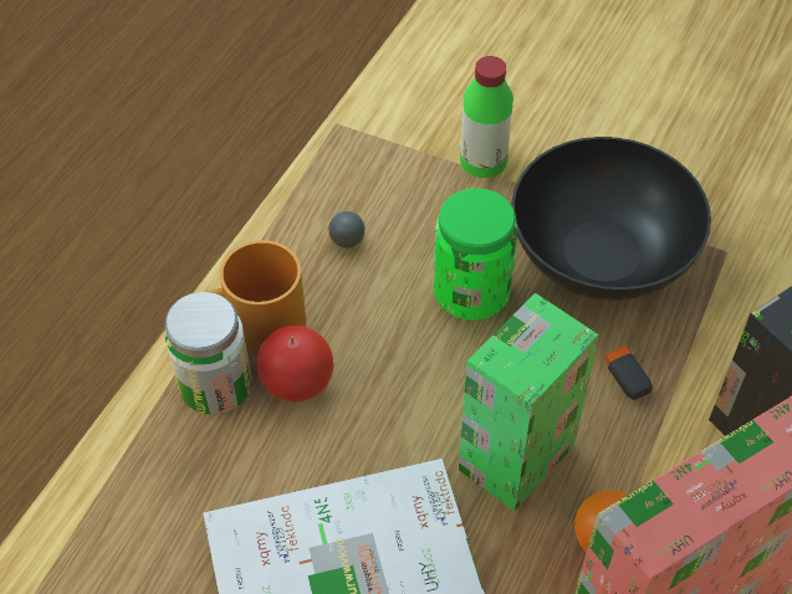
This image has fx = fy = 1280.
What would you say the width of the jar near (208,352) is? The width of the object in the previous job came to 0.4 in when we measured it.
~2.6 in
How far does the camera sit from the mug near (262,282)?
~48.3 in
